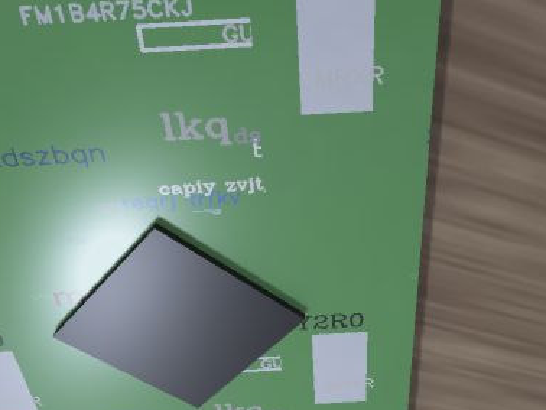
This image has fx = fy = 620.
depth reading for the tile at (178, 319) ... 0.2 m
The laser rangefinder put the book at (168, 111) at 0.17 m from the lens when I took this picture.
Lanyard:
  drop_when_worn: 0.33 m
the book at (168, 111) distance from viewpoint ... 0.17 m
